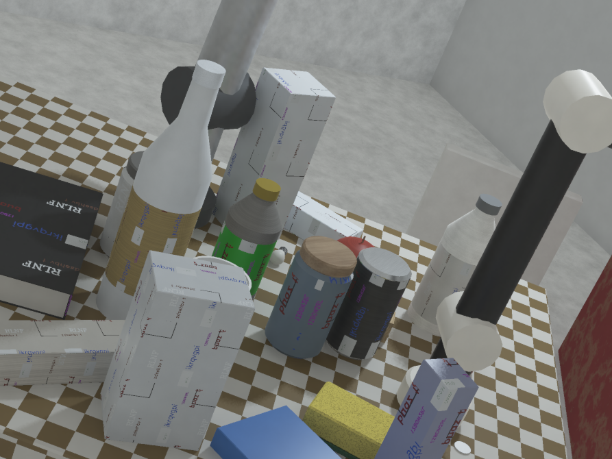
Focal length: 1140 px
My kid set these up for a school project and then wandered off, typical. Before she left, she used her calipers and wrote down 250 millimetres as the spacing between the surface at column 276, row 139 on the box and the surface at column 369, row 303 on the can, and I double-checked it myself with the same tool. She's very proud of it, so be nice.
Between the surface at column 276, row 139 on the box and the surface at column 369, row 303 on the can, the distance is 250 millimetres.
